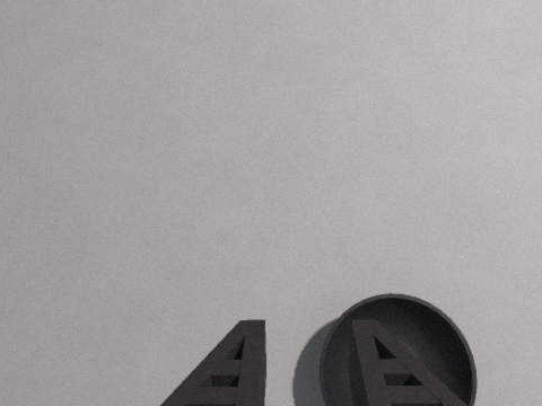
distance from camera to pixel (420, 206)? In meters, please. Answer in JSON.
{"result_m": 0.357}
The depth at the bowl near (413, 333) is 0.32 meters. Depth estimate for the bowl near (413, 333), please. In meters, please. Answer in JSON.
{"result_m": 0.32}
